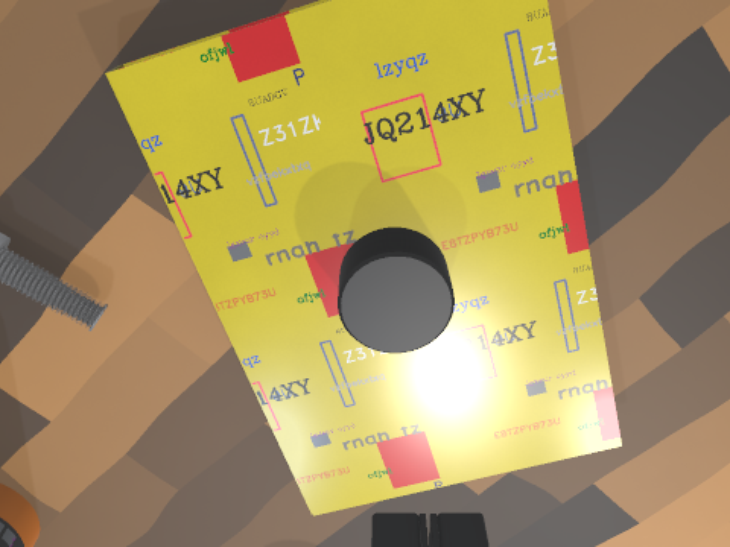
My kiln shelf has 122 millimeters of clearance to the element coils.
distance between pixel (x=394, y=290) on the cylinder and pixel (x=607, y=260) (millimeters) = 89
